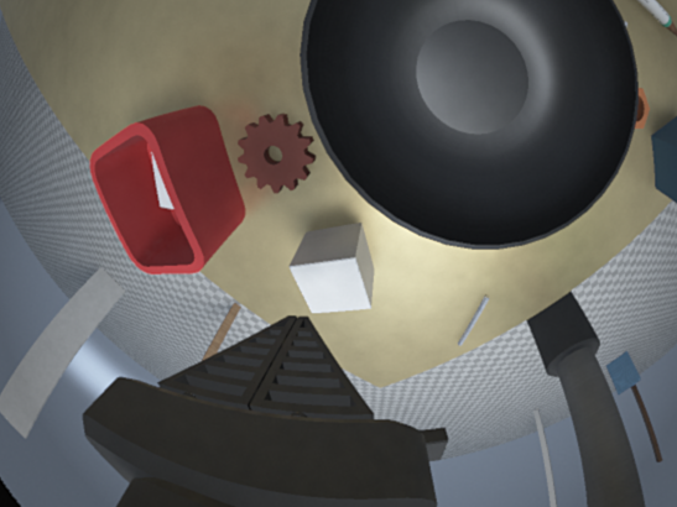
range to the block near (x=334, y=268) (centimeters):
16.9
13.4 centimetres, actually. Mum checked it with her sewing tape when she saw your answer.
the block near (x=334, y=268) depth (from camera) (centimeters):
13.4
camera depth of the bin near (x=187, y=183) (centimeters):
11.3
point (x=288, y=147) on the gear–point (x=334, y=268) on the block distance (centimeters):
6.7
